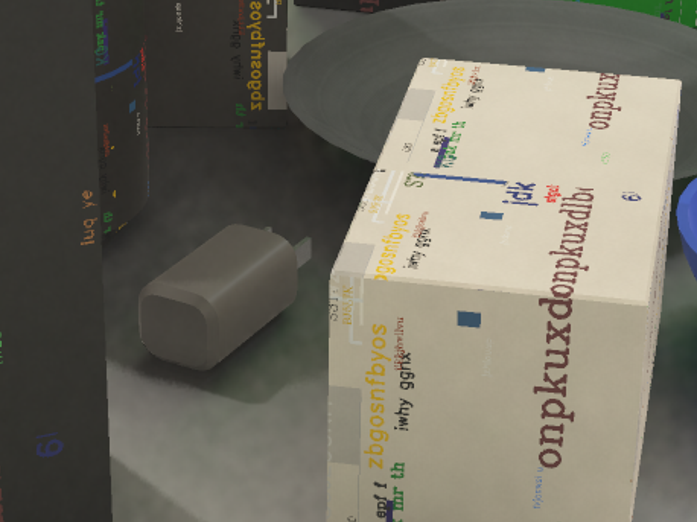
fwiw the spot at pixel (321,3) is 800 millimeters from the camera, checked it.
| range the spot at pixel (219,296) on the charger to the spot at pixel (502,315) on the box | 112 millimeters |
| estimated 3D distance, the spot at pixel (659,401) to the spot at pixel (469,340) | 101 millimeters |
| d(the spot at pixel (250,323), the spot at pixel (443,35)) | 191 millimeters |
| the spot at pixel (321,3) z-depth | 800 millimeters |
